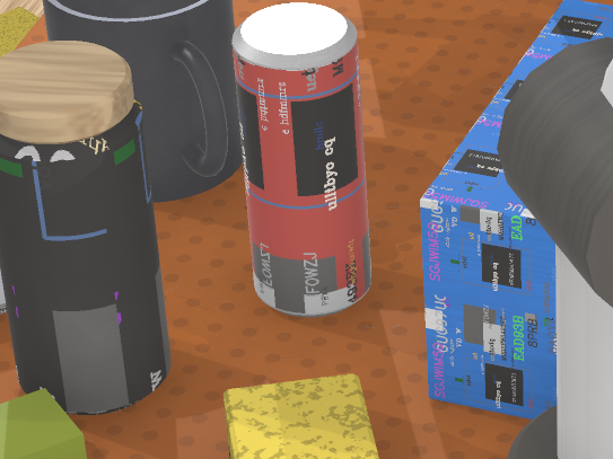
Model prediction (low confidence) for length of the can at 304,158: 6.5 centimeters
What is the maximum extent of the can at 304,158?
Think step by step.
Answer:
Distance: about 117.0 cm
Endpoints: (292, 4), (313, 315)
Size in the image = sqrt((313 - 292)^2 + (315 - 4)^2) = 312 px
Focal length: about 2680 px
Real size = distance * size in the image / focal length = 117.0 * 312 / 2680 = 13.6 cm
